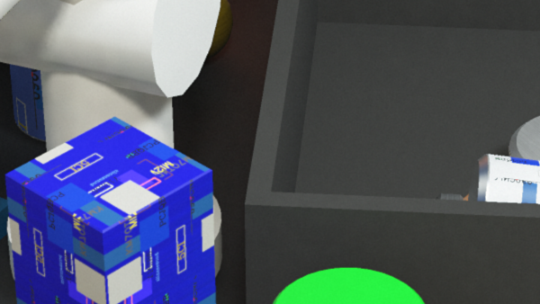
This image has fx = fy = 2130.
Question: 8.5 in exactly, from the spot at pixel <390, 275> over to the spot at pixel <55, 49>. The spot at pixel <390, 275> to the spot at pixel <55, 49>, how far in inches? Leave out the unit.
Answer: 8.5

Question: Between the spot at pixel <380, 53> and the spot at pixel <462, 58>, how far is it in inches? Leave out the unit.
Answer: 2.2

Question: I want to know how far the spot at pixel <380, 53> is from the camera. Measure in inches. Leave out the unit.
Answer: 57.6

